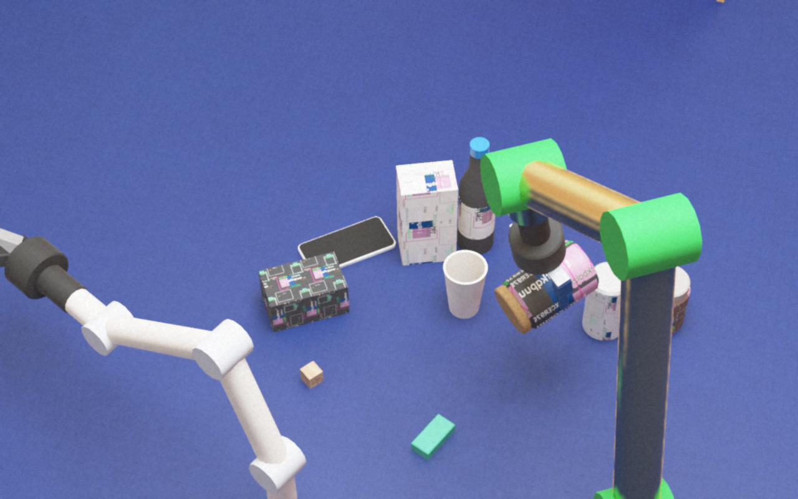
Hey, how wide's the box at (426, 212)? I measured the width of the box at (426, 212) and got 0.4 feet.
0.4 feet
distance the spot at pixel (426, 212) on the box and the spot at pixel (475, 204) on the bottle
Around 0.3 feet
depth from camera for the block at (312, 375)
Around 9.1 feet
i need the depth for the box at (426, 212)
Around 9.4 feet
